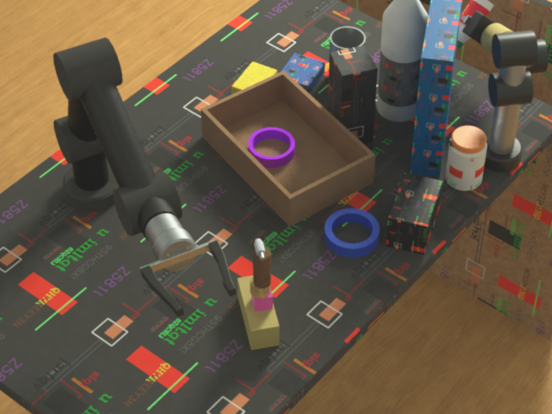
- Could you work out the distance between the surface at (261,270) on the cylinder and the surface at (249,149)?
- Approx. 0.45 m
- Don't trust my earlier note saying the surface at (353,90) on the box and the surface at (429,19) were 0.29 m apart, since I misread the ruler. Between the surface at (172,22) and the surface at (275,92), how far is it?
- Approx. 1.69 m
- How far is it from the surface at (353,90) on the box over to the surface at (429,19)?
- Approx. 0.2 m
